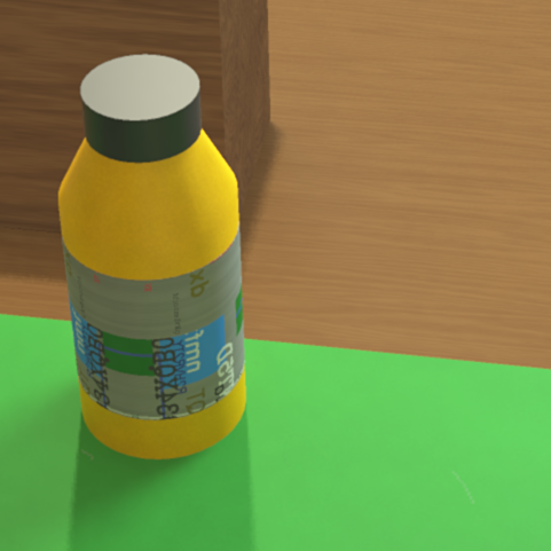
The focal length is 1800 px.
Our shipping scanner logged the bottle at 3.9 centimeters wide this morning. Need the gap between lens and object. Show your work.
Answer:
Real size = 3.9 cm (your figure)
Edge pixels: (64, 261), (240, 252)
Apparent size = √((240 - 64)² + (261 - 252)²) = 176 px
Distance = focal length · real size / apparent size = 1800 · 3.9 / 176 = 39.9 cm
